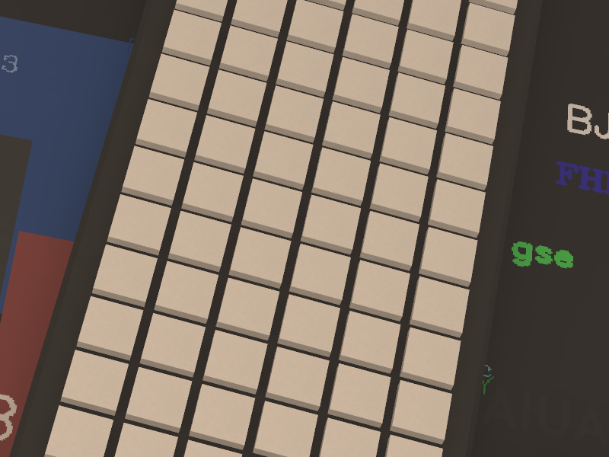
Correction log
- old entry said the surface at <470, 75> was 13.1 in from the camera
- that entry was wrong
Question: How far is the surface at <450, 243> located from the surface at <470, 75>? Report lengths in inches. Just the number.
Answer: 2.7

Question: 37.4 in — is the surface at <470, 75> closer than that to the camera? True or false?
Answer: True

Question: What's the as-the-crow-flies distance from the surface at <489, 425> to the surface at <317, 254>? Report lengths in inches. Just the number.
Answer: 2.9

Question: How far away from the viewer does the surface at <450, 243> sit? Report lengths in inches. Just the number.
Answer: 26.3

